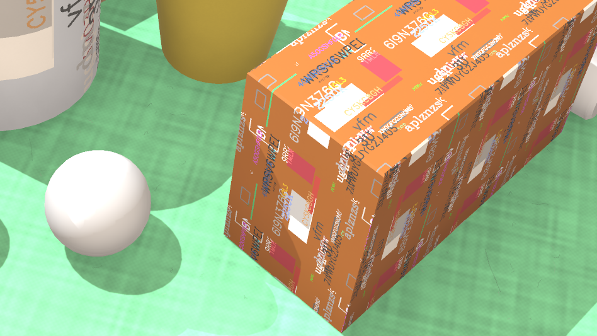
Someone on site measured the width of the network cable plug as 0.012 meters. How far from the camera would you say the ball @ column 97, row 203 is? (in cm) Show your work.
True size ~ 3.9 cm
Edge pixels: (45, 203), (150, 203)
Size in pixels = 150 - 45 = 105 px
Focal length ~ 1300 px
Depth = focal length * true size / size in pixels = 1300 * 3.9 / 105 = 48.3 cm
